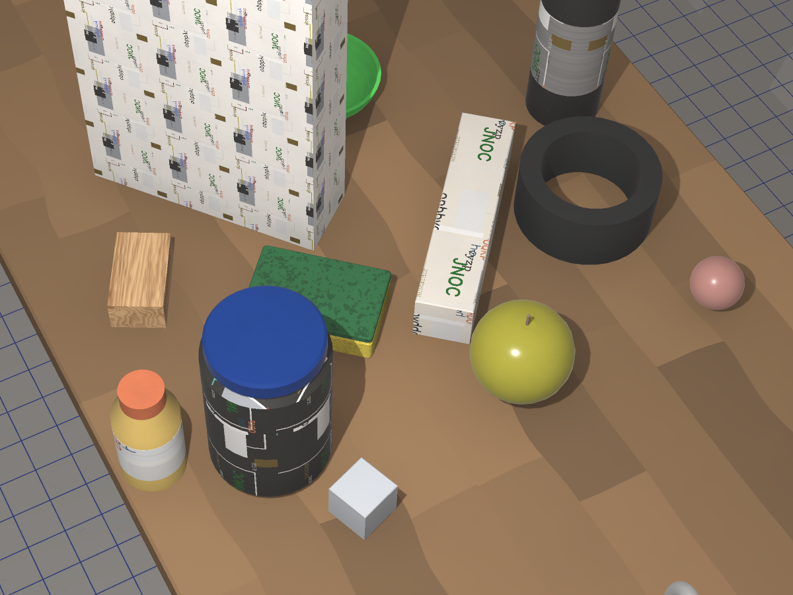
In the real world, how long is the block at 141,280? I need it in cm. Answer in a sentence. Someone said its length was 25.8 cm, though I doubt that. The longest visible dimension of the block at 141,280 is 7.1 cm.
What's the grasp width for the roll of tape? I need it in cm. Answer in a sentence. Width-wise, the roll of tape comes in at 10.4 cm.
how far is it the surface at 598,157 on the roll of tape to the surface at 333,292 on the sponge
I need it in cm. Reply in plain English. Straight-line distance, the surface at 598,157 on the roll of tape to the surface at 333,292 on the sponge: 24.6 cm.
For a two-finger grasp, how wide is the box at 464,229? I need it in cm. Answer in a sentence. The box at 464,229 has a width of 4.3 cm.
